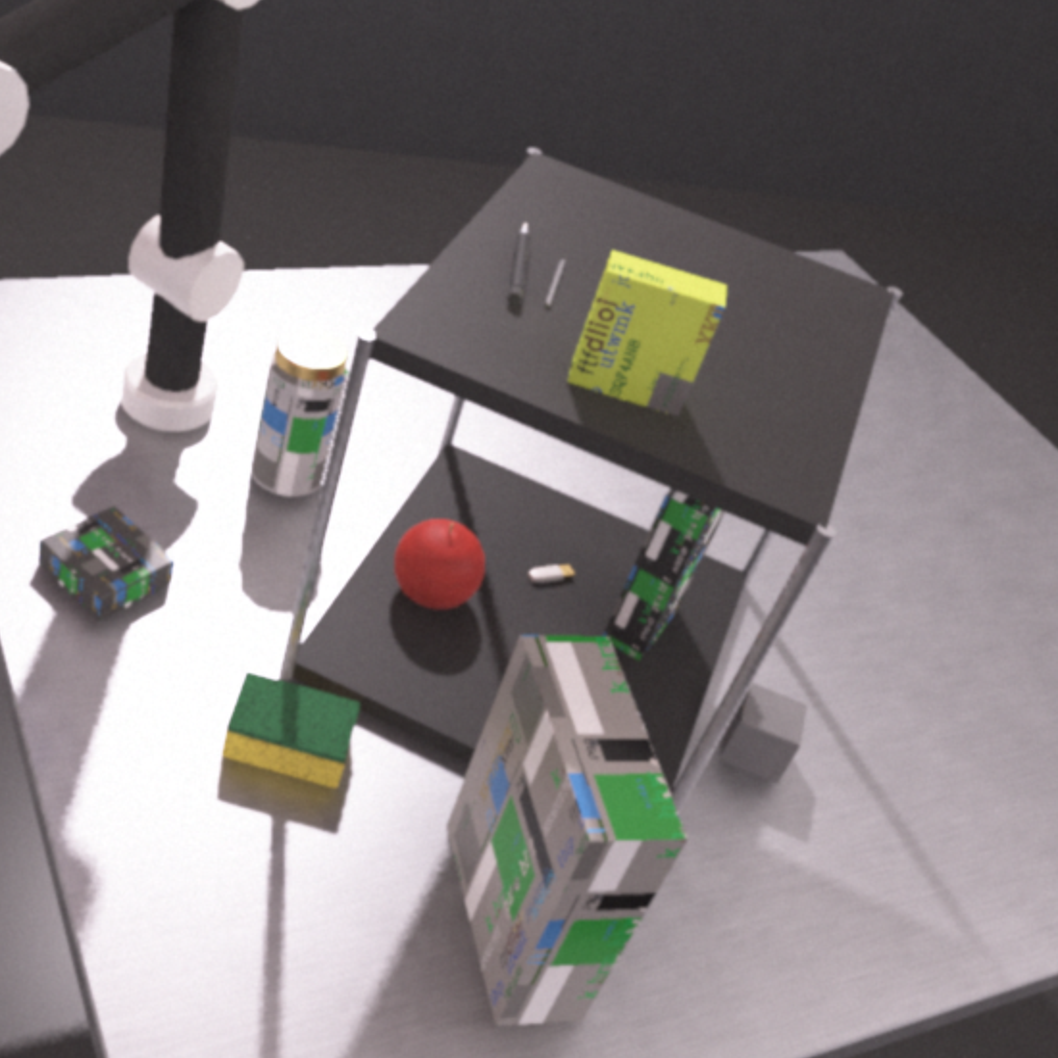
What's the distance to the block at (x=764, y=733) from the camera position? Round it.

110 centimetres

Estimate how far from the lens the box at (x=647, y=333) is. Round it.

86 centimetres

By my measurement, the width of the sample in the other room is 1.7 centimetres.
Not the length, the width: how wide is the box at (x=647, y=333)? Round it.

8 centimetres

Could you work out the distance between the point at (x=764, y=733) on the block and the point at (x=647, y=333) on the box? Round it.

40 centimetres

